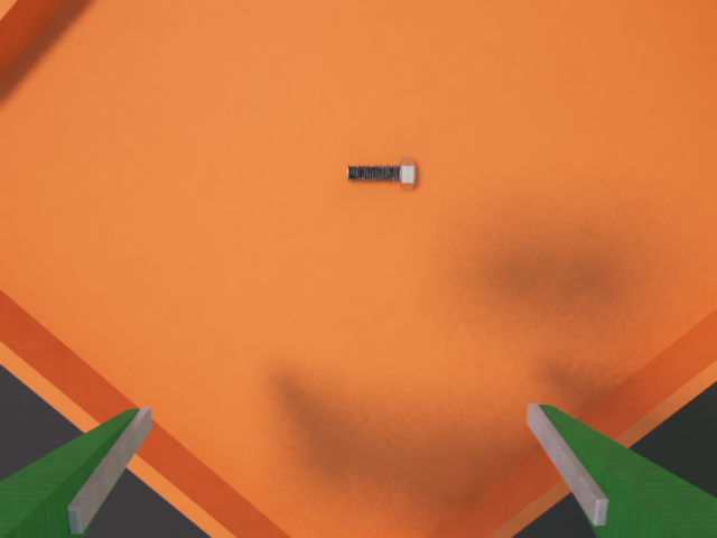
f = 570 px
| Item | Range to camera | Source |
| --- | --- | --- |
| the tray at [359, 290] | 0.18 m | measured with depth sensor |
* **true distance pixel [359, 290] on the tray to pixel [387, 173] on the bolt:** 0.04 m.
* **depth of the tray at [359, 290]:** 0.18 m.
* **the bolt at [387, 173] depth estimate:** 0.16 m.
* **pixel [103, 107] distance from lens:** 0.16 m.
